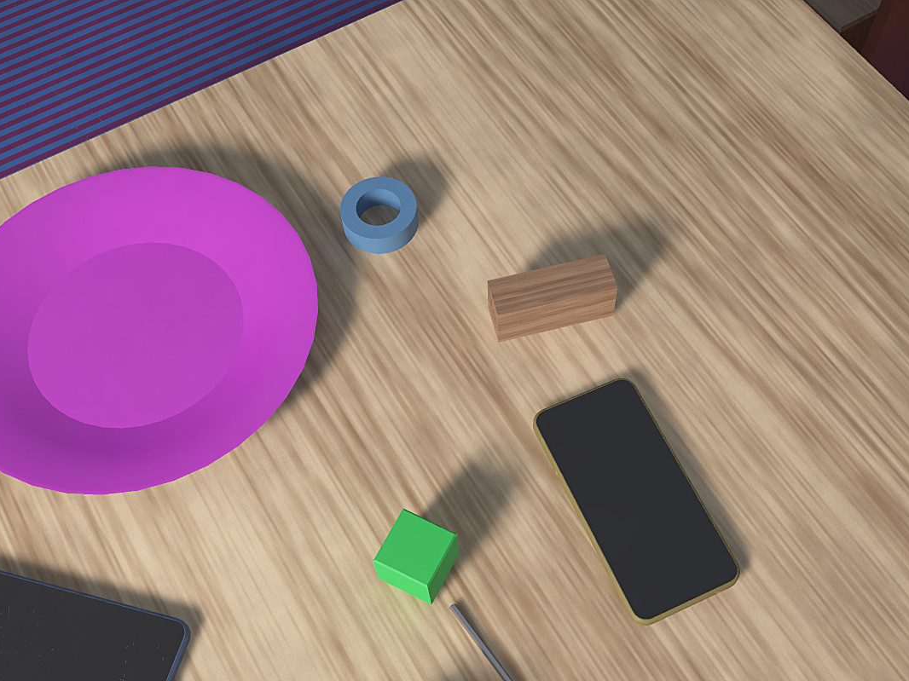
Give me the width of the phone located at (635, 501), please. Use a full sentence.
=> The true width of the phone located at (635, 501) is 74 mm.
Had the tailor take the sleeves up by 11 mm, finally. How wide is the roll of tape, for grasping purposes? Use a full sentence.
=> Width-wise, the roll of tape comes in at 53 mm.
